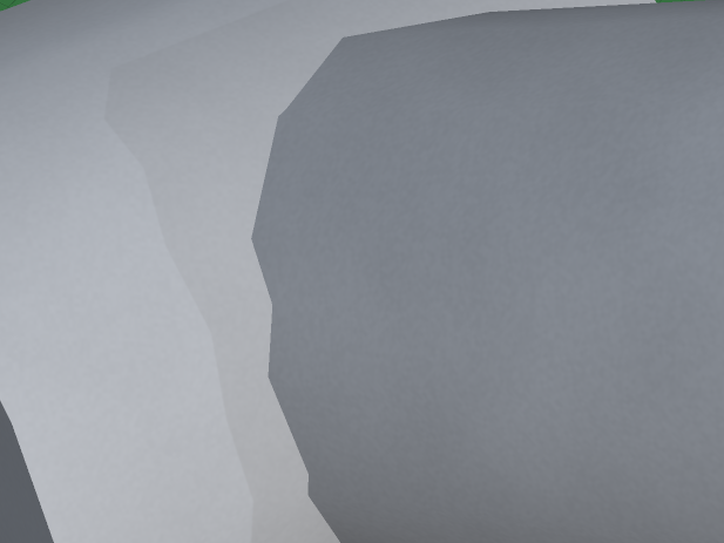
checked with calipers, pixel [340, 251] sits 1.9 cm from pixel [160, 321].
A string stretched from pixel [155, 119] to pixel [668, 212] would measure 5.9 cm.
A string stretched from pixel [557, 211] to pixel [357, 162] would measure 2.6 cm.
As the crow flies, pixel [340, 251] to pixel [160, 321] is 1.9 cm.
